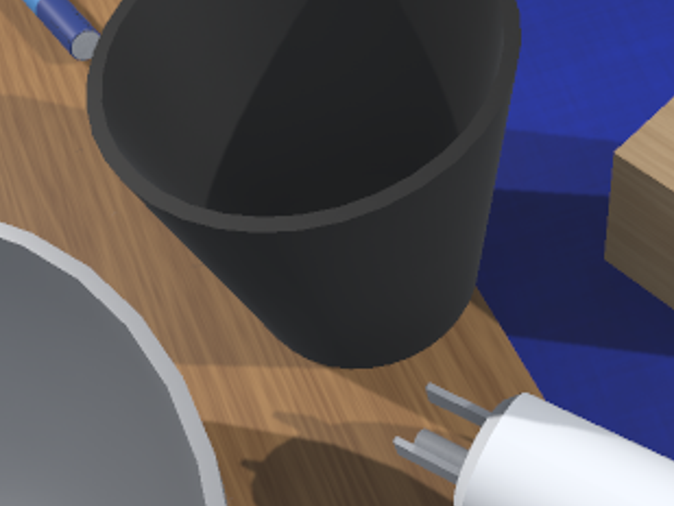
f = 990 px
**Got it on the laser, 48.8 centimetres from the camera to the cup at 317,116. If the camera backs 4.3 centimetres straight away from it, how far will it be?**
That comes to 53.1 centimetres.

